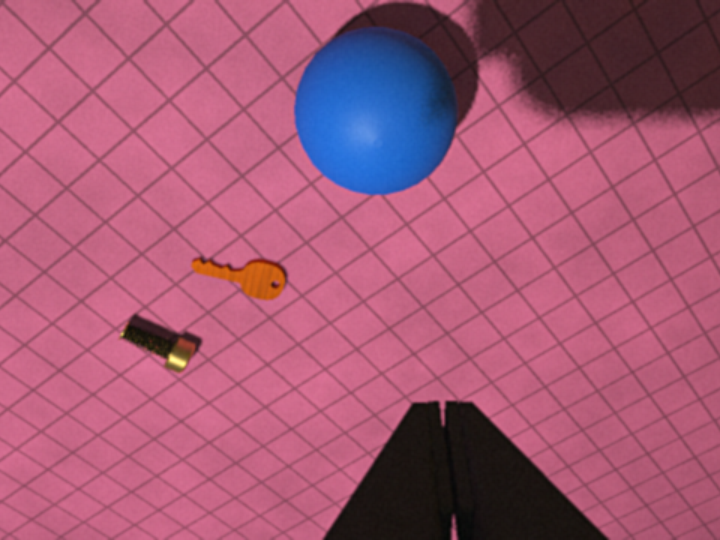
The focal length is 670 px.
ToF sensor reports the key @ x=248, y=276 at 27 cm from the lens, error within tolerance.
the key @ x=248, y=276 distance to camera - 27 cm
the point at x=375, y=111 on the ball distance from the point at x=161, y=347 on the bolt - 14.9 cm
